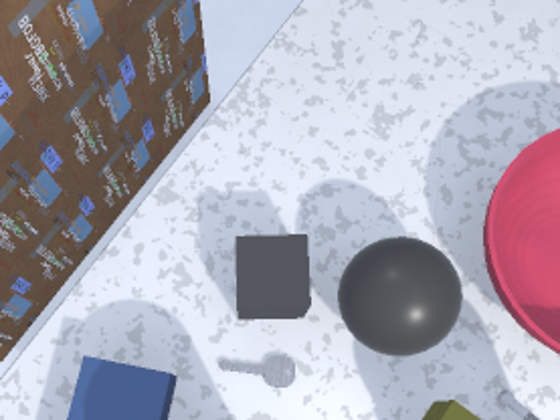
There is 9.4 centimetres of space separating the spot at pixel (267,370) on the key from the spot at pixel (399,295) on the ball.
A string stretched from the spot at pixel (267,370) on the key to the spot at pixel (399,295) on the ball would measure 9.4 centimetres.
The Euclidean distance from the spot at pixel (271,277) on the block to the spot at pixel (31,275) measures 67.6 centimetres.
